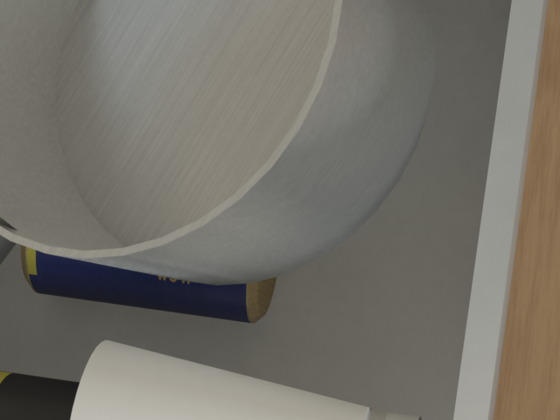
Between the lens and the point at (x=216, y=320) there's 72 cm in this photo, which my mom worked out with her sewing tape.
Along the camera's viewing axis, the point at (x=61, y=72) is 66.3 cm out.
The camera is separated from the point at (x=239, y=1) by 63.3 cm.
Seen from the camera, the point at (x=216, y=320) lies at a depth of 72 cm.
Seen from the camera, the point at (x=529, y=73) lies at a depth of 58.4 cm.
